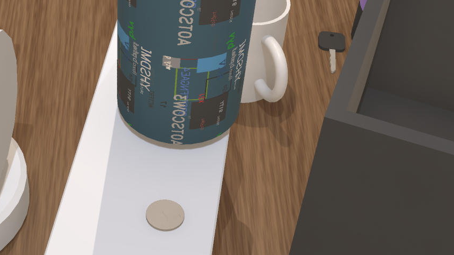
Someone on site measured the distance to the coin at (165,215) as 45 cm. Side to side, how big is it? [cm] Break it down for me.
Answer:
Distance ~ 45.0 cm (given)
Edges: (146, 215), (184, 215)
Size in pixels = 184 - 146 = 38 px
Focal length ~ 850 px
True size = distance * size in pixels / focal length = 45.0 * 38 / 850 = 2.0 cm
